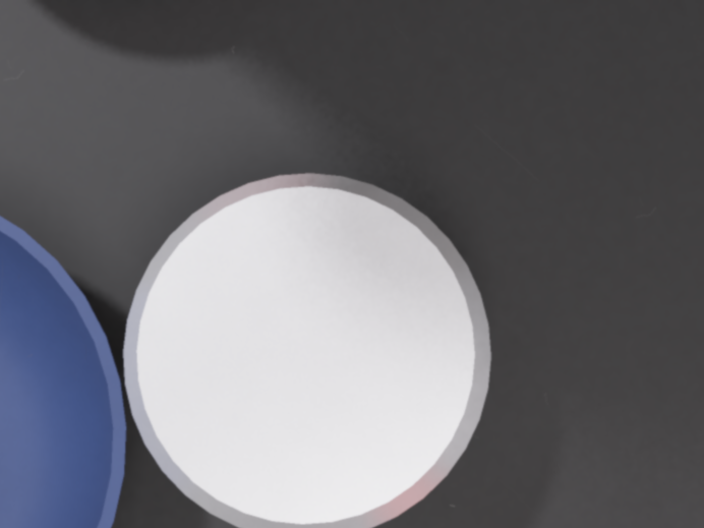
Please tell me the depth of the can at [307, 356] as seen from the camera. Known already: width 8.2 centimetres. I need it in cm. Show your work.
Actual span ≈ 8.2 cm (your figure)
Opposite edges: (177, 486), (436, 227)
Span in pixels = √((436 - 177)² + (486 - 227)²) = 366 px
Focal length ≈ 1170 px
Depth = focal length · actual span / span in pixels = 1170 · 8.2 / 366 = 26.2 cm
